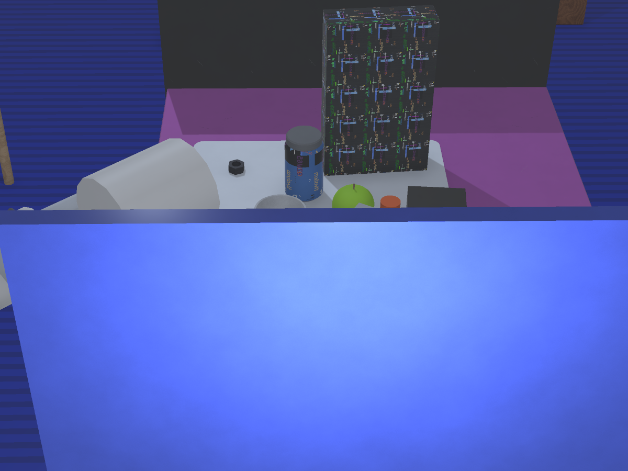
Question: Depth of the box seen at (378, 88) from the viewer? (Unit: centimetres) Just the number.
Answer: 182

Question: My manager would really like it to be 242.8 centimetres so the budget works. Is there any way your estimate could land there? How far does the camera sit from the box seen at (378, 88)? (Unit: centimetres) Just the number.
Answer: 182

